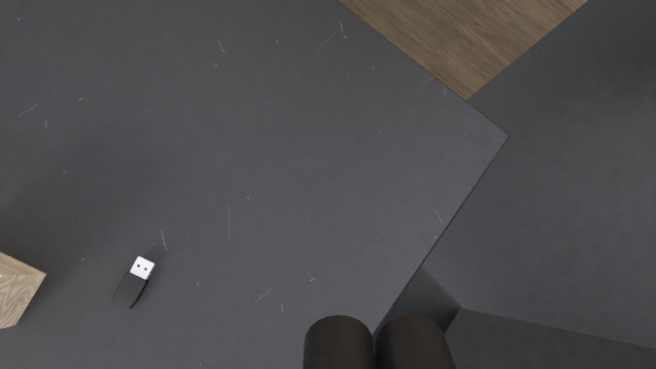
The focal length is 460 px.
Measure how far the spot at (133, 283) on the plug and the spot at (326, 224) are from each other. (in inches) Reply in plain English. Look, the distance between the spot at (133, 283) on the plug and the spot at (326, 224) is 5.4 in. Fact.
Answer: The 3D distance between the spot at (133, 283) on the plug and the spot at (326, 224) comes to 5.4 in.
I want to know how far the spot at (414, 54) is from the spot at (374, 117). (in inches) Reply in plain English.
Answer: The distance from the spot at (414, 54) to the spot at (374, 117) is 19.7 in.
